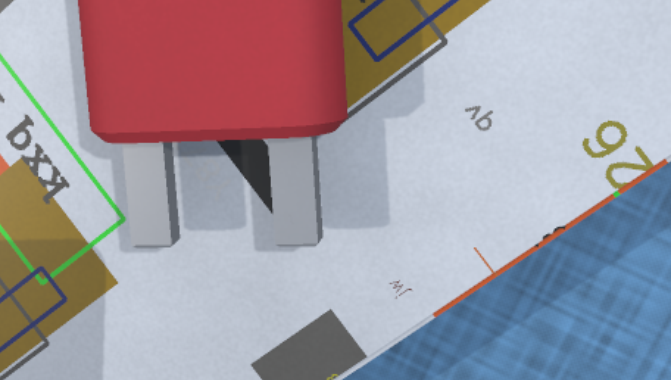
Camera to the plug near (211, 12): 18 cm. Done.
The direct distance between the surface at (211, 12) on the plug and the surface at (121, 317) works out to 7.6 cm.
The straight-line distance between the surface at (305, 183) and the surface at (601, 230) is 8.9 cm.
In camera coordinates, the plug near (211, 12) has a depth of 18 cm.
